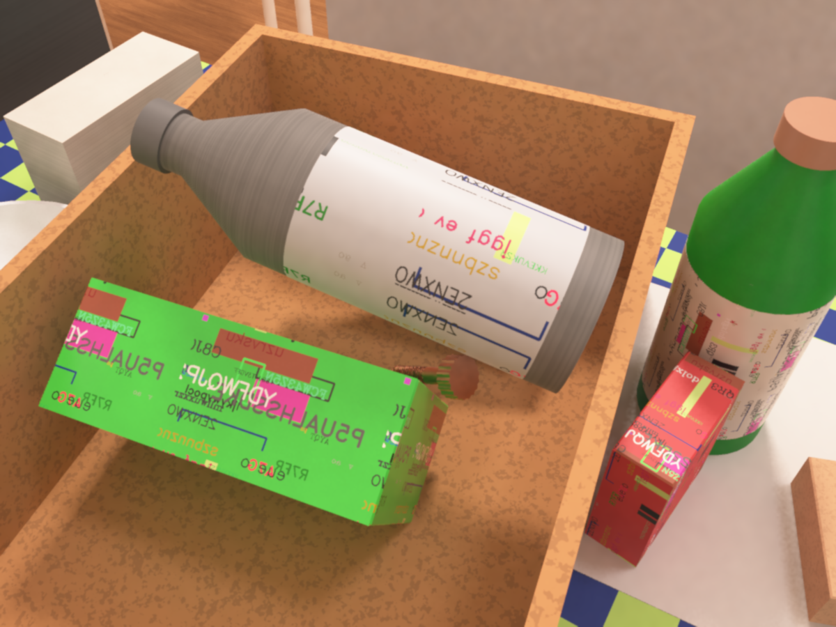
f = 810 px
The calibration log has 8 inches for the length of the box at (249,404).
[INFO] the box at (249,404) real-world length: 8 inches
